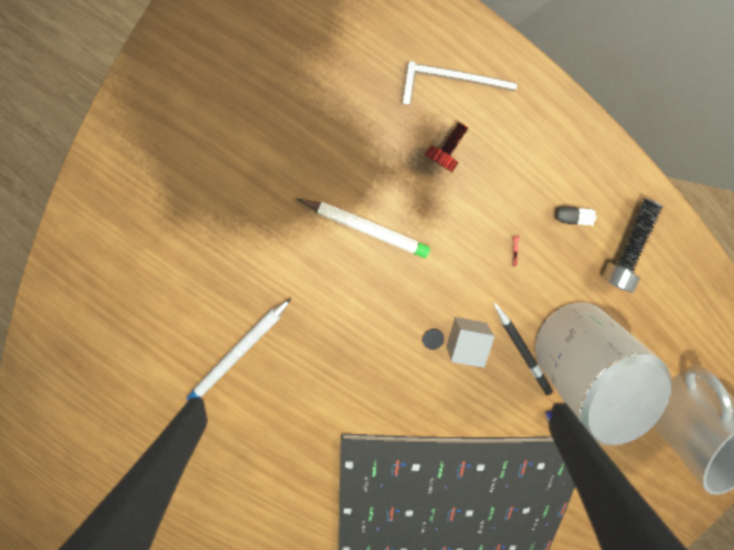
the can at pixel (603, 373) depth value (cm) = 26
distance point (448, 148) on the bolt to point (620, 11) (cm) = 59
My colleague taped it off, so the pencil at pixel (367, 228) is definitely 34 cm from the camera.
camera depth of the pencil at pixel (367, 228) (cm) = 34
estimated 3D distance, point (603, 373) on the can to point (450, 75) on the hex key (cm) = 23
